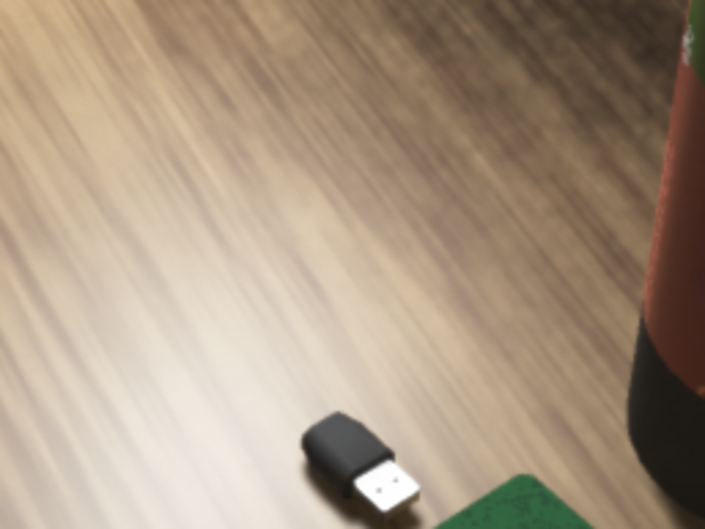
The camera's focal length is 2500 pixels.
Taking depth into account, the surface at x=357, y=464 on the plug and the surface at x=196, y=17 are 0.193 m apart.
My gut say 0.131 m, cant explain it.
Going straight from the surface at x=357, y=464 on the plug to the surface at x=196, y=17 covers 0.193 m.
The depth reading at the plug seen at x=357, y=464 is 0.618 m.
